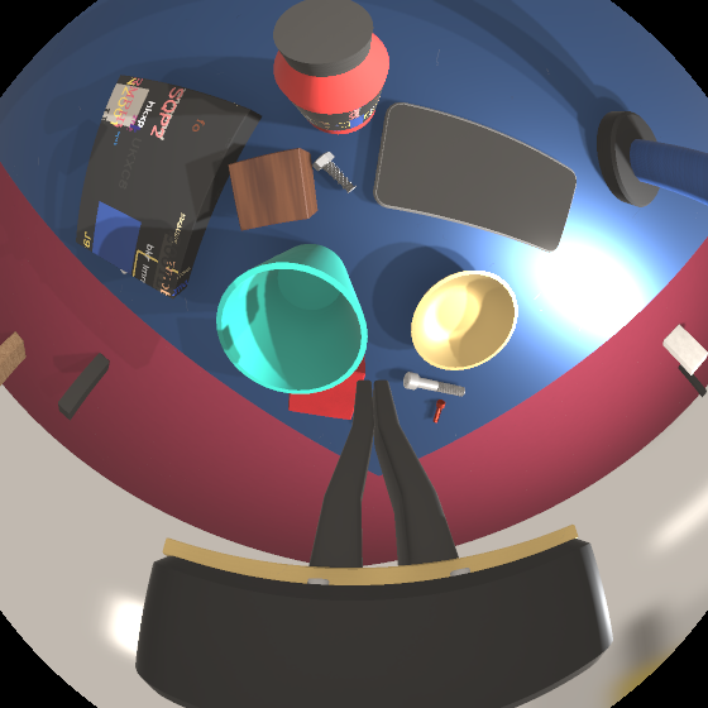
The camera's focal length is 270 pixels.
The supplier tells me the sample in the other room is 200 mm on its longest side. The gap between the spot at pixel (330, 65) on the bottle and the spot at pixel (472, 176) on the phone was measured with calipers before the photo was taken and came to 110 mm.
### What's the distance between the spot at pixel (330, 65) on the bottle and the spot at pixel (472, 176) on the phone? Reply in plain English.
Measured in 3D, the distance from the spot at pixel (330, 65) on the bottle to the spot at pixel (472, 176) on the phone is 110 mm.

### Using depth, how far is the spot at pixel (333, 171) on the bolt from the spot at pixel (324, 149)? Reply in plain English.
A straight line from the spot at pixel (333, 171) on the bolt to the spot at pixel (324, 149) would be 16 mm long.

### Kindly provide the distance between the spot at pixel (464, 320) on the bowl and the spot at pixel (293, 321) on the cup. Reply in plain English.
As the crow flies, the spot at pixel (464, 320) on the bowl to the spot at pixel (293, 321) on the cup is 116 mm.

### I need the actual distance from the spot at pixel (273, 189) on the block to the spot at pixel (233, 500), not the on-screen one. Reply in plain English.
As the crow flies, the spot at pixel (273, 189) on the block to the spot at pixel (233, 500) is 2317 mm.

